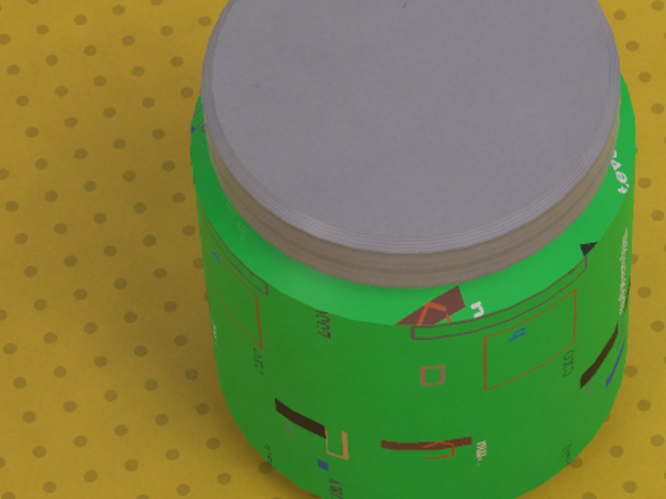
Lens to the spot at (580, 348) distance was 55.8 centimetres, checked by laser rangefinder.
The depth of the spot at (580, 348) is 55.8 centimetres.
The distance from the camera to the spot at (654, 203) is 61.2 centimetres.
